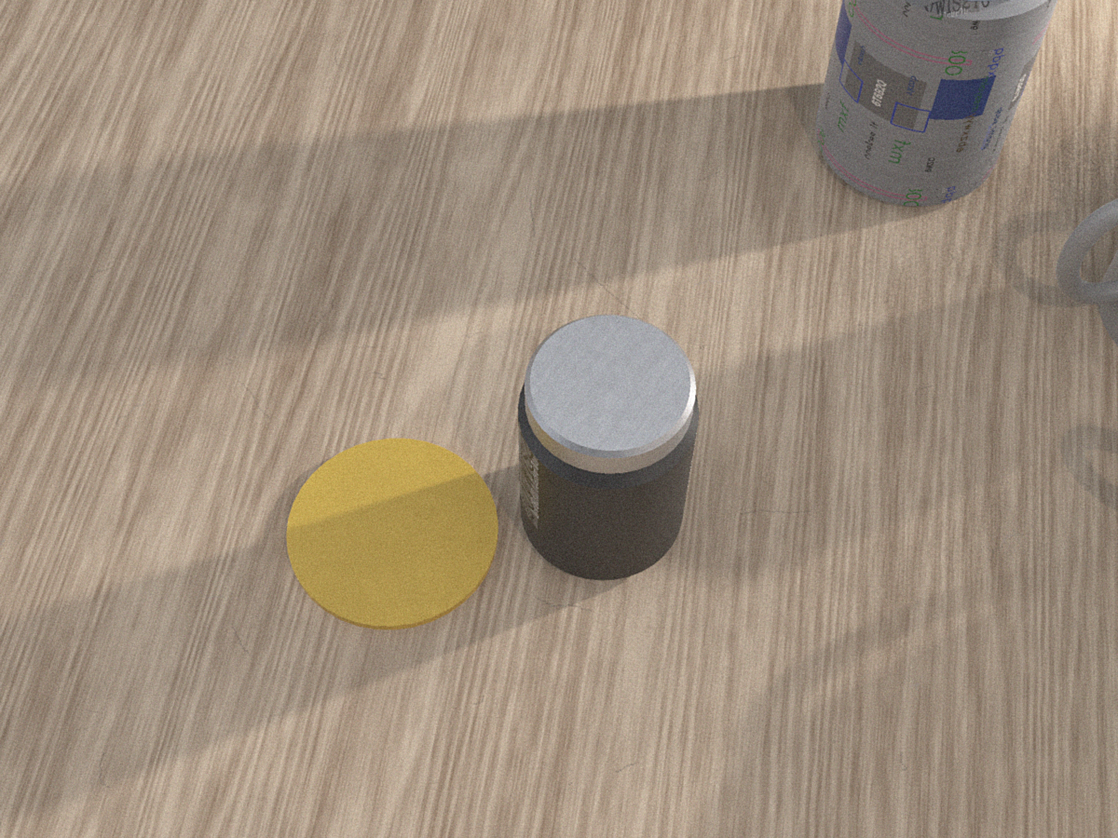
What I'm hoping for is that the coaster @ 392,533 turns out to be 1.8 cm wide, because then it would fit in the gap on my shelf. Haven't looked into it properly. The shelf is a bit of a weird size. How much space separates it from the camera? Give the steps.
True span ≈ 8.8 cm
Opposite edges: (290, 563), (494, 505)
Apparent span = sqrt((494 - 290)^2 + (563 - 505)^2) = 212 px
Focal length ≈ 1550 px
Depth = focal length * true span / apparent span = 1550 * 8.8 / 212 = 64.3 cm
